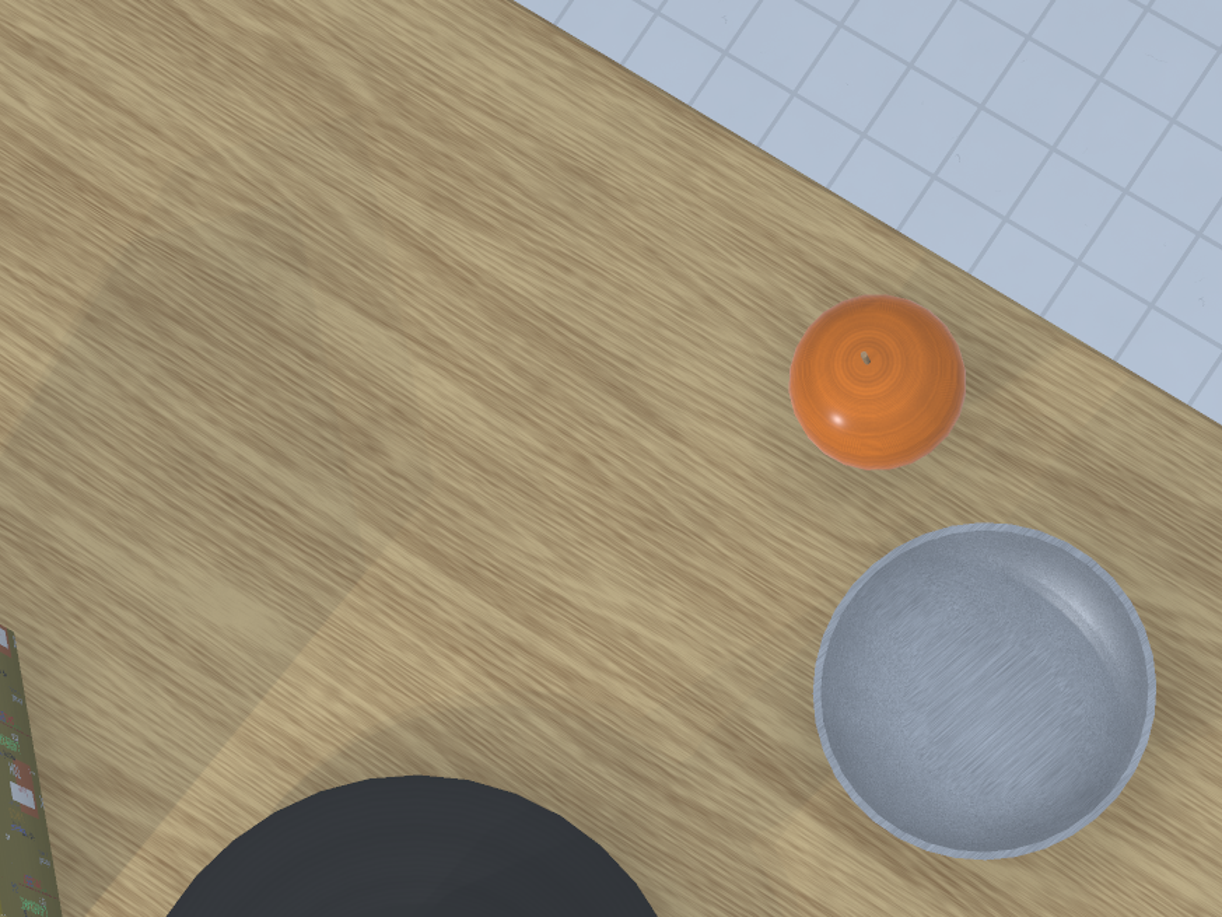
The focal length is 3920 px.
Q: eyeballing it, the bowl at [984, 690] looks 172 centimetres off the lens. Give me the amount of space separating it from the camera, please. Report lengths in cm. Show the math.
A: True size ≈ 13.0 cm
Edge pixels: (864, 811), (1104, 570)
Apparent size = √((1104 − 864)² + (811 − 570)²) = 340 px
Depth = focal length × true size / apparent size = 3920 × 13.0 / 340 = 149.9 cm
